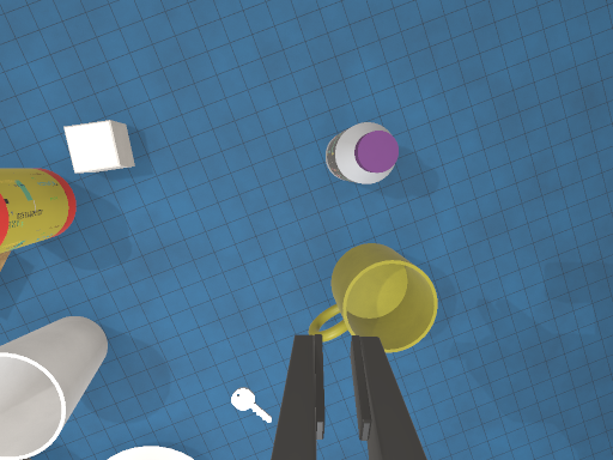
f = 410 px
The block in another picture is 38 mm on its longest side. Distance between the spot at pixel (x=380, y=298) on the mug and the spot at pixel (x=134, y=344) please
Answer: 262 mm.
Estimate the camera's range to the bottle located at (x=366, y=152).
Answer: 294 mm.
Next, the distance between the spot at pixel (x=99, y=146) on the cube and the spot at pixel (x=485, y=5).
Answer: 387 mm.
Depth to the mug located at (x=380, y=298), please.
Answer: 435 mm.
